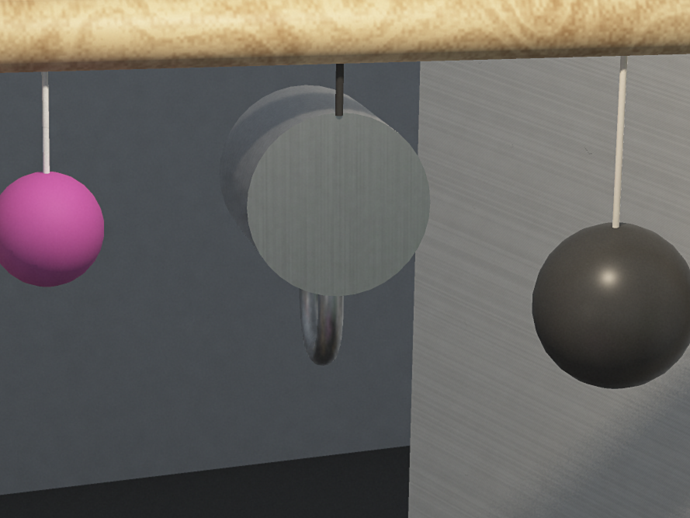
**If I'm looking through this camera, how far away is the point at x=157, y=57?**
39.6 in.

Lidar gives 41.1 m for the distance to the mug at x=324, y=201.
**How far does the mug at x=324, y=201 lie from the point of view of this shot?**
41.1 m can't be right. It looks like about 41.1 in.

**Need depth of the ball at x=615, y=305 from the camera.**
41.4 in, roughly.

